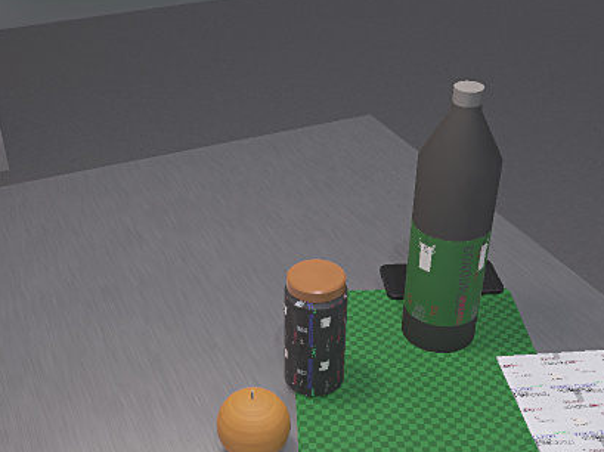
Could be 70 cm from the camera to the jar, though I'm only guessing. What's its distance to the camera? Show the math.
True size ≈ 15.0 cm
Edges: (316, 260), (316, 395)
Apparent size = 395 - 260 = 135 px
Focal length ≈ 840 px
Depth = focal length · true size / apparent size = 840 · 15.0 / 135 = 93.3 cm
